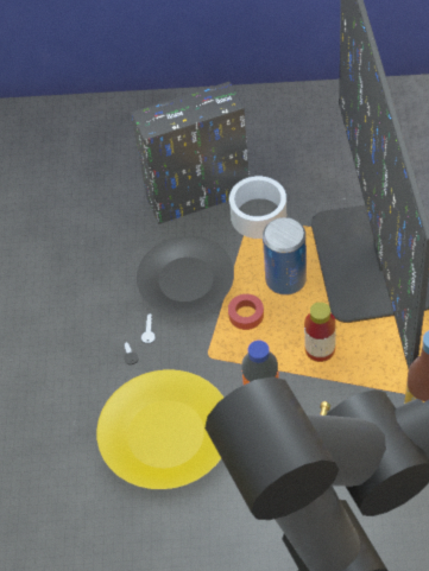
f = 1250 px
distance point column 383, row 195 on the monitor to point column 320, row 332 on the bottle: 0.7 ft
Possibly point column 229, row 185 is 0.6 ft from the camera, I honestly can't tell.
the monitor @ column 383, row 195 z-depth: 5.8 ft
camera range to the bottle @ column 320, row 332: 6 ft
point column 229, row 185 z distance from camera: 6.8 ft
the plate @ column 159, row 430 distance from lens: 6.1 ft
